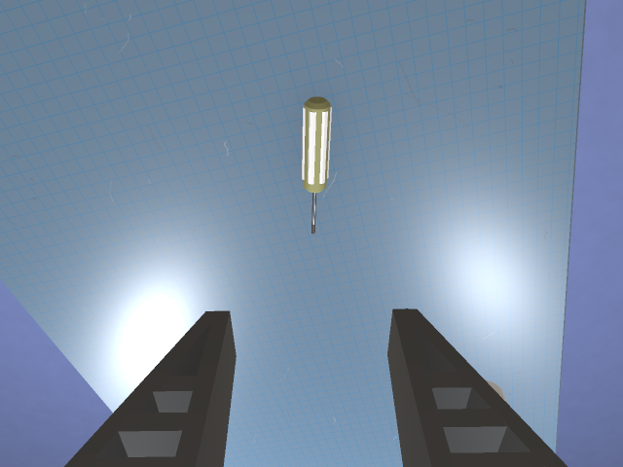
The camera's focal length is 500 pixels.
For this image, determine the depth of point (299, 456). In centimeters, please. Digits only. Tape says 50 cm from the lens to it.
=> 50
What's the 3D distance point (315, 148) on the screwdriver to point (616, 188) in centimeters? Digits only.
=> 93
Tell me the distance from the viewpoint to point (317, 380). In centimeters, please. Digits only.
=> 43
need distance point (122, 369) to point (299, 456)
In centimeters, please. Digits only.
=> 20
